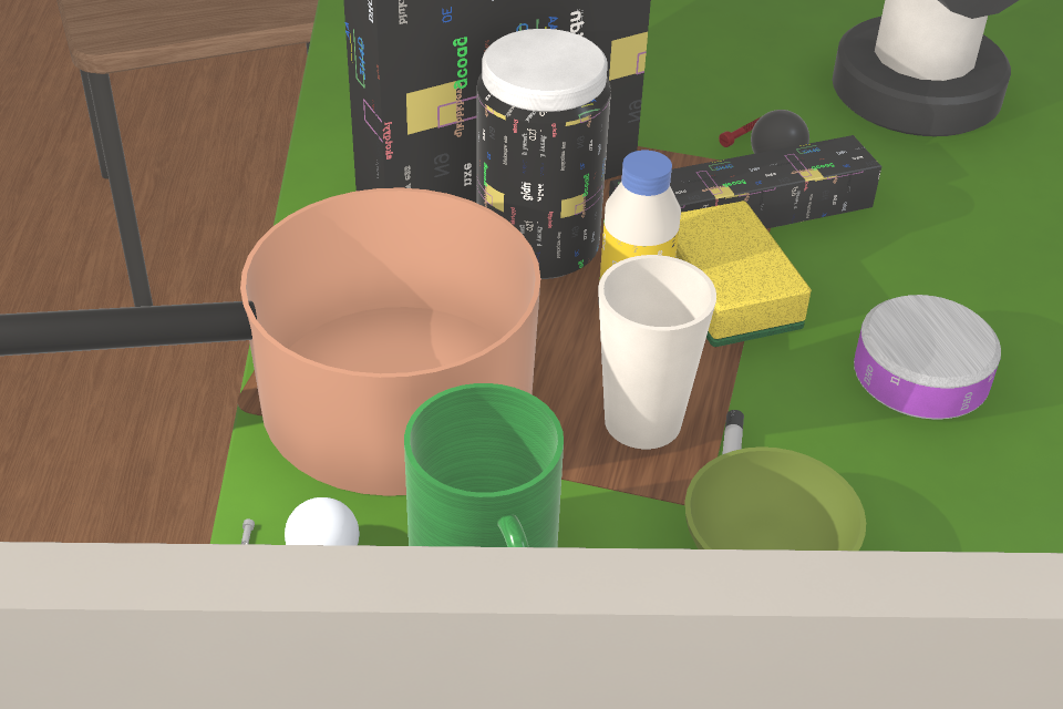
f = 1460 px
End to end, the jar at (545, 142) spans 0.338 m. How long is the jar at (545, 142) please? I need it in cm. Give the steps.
Physical size ≈ 33.8 cm (your figure)
No estimate is needed, so the answer is 33.8 cm.
